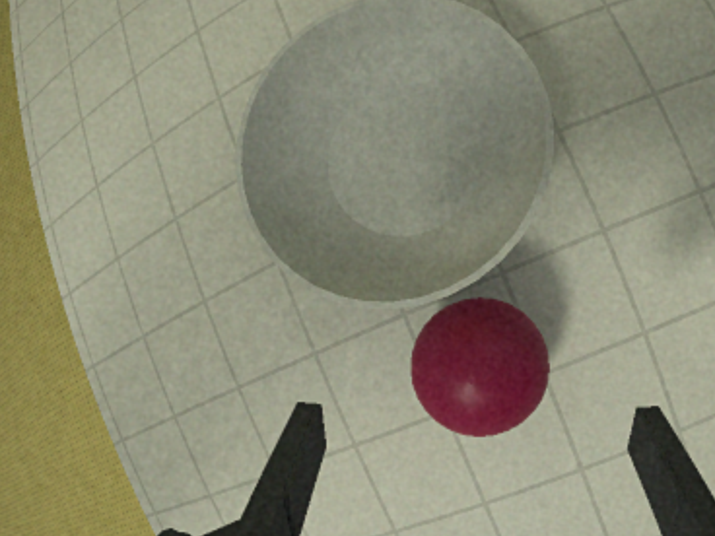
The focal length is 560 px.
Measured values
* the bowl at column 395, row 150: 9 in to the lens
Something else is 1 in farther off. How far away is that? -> 10 in.
